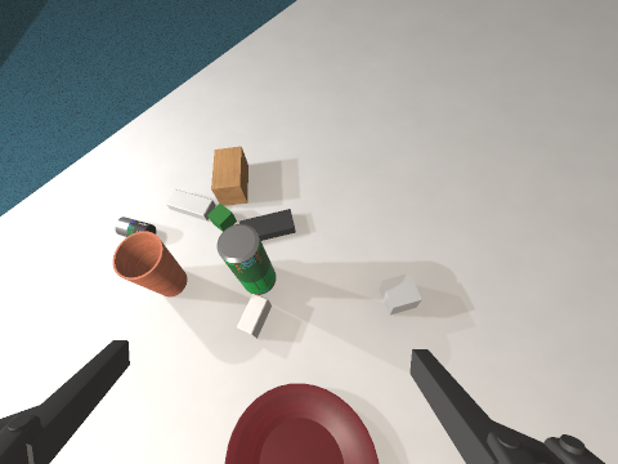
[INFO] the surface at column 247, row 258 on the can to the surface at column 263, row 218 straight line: 0.164 m.
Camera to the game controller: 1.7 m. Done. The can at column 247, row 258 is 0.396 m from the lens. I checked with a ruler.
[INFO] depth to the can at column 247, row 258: 0.396 m.
